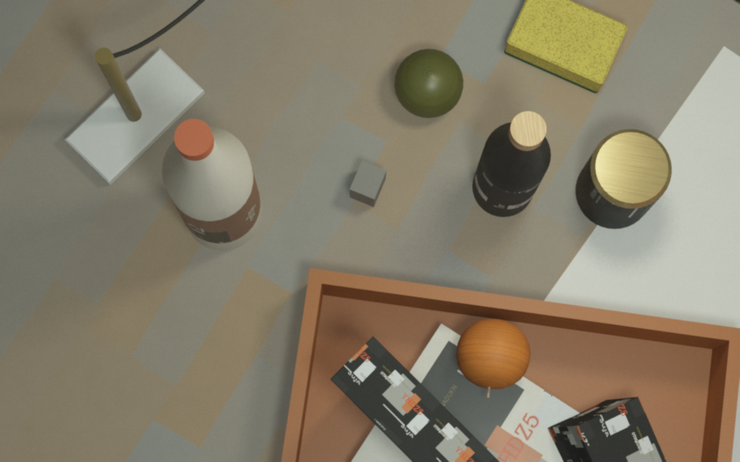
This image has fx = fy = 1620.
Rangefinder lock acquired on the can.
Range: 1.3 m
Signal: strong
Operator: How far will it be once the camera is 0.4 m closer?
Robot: 0.9 m
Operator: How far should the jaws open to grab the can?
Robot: 0.06 m
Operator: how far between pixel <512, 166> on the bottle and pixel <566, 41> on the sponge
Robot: 0.19 m
